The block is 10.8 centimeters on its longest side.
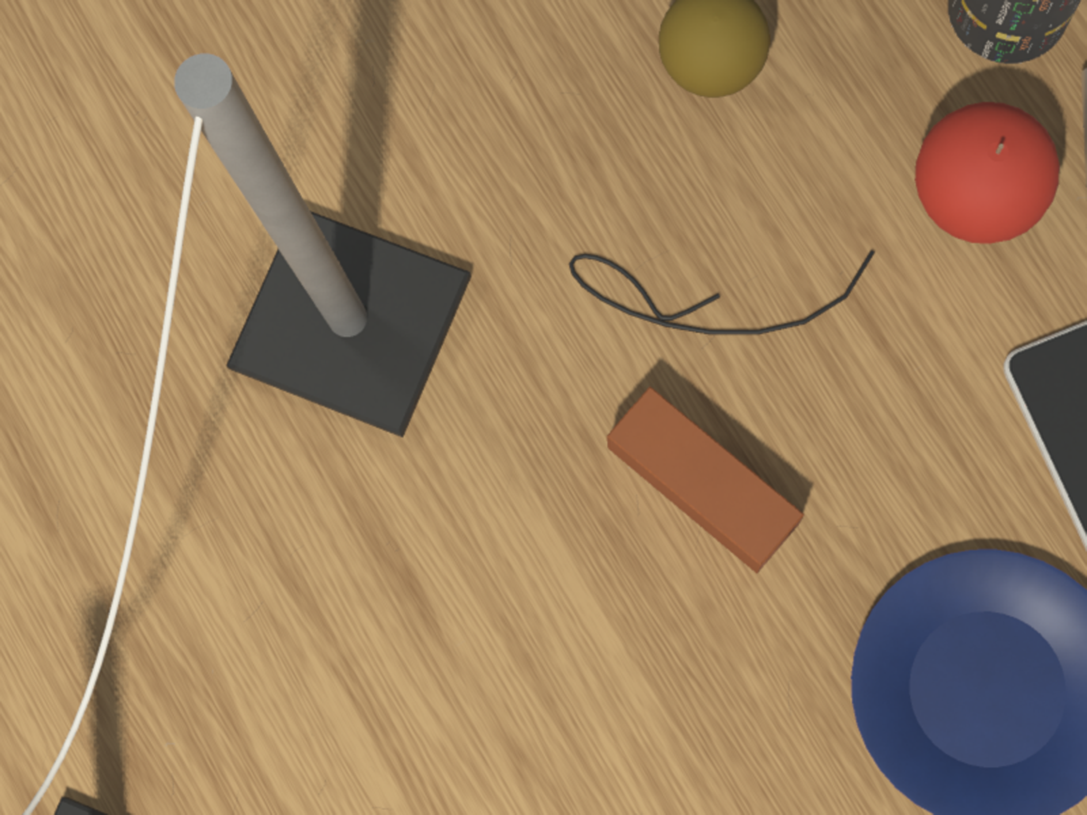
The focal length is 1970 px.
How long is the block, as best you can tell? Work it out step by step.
Physical span = 10.8 cm, as given
Answer: 10.8 cm
